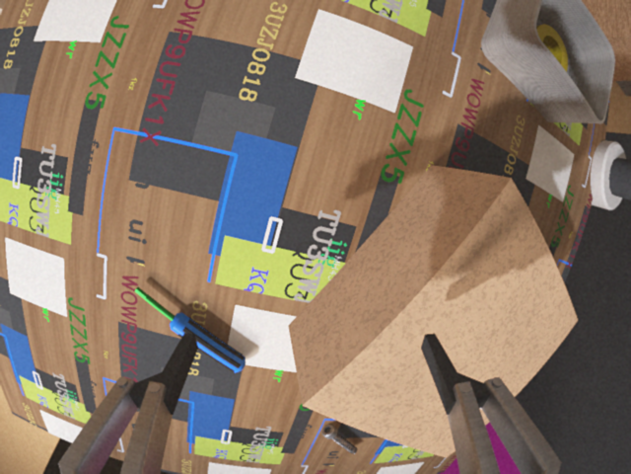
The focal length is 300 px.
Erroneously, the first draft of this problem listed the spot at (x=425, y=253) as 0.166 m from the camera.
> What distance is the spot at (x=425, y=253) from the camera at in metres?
0.164 m.
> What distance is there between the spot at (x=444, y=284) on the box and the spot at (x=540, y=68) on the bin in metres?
0.196 m.
